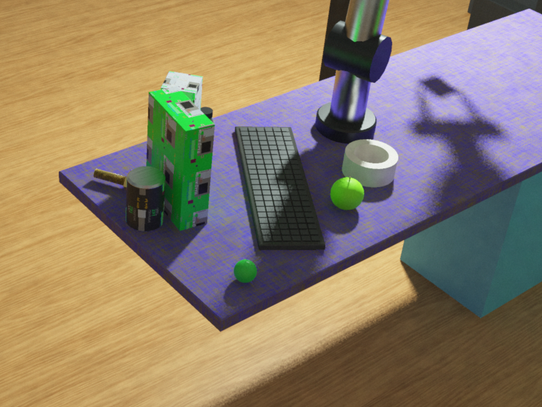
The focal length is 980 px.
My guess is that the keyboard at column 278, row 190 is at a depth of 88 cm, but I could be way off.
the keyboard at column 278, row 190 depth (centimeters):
204
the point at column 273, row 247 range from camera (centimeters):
190
